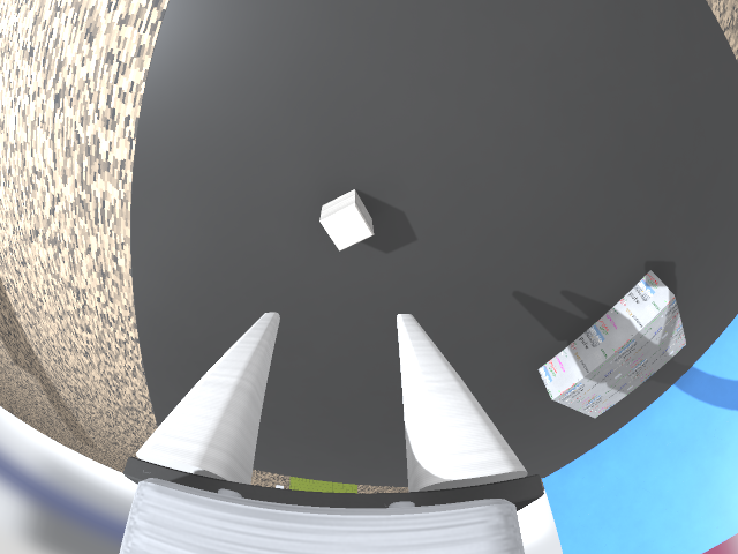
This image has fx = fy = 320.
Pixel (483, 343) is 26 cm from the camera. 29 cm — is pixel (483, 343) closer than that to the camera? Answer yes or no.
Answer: Yes.
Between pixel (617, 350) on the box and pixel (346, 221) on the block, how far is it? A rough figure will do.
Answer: 26 cm.
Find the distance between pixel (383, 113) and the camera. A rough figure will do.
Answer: 15 cm.
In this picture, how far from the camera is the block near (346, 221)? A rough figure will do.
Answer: 16 cm.
